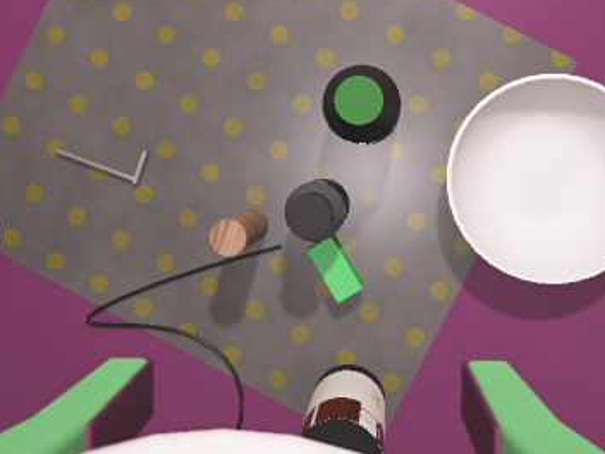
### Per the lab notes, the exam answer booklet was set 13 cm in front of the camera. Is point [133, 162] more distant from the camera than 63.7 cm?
no

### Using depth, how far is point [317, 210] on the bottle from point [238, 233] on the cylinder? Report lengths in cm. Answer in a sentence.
The vector from point [317, 210] on the bottle to point [238, 233] on the cylinder has a length of 5.7 cm.

